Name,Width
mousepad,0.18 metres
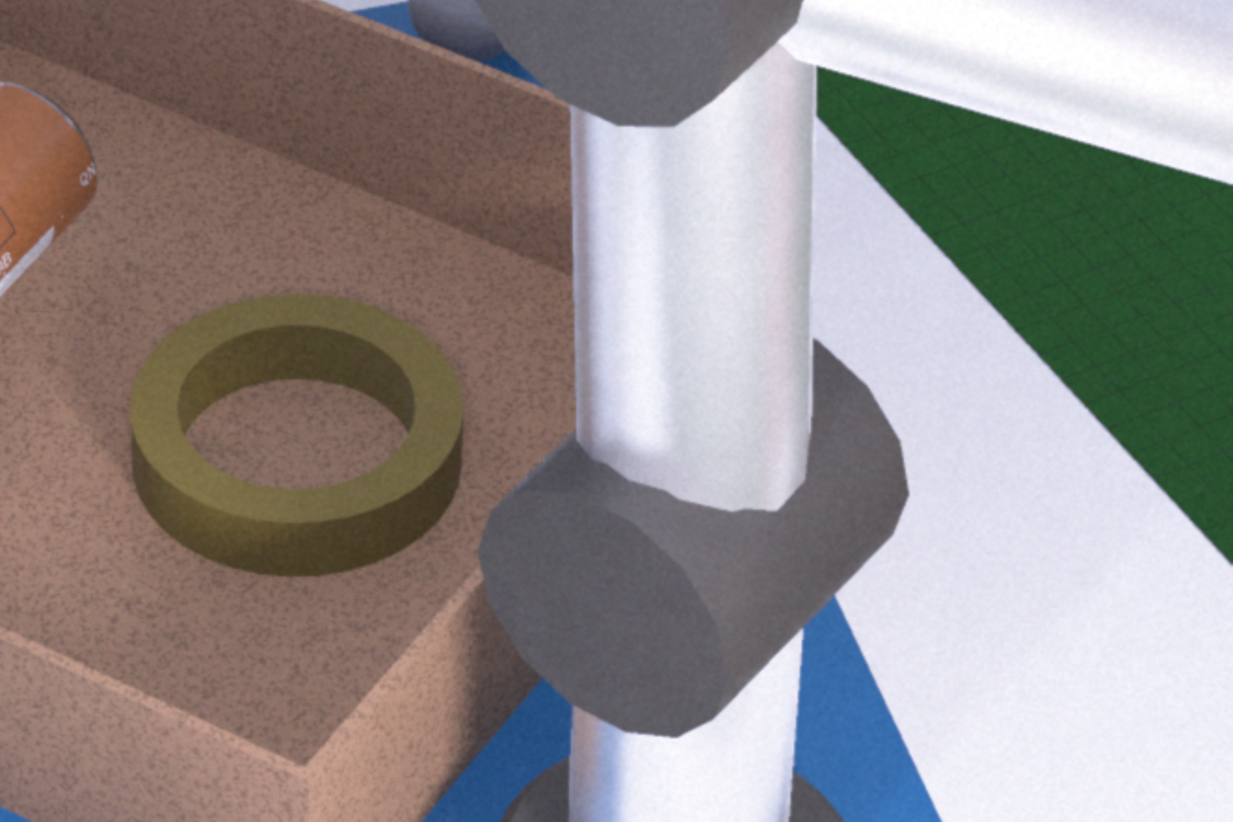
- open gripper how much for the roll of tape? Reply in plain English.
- 0.1 metres or so.
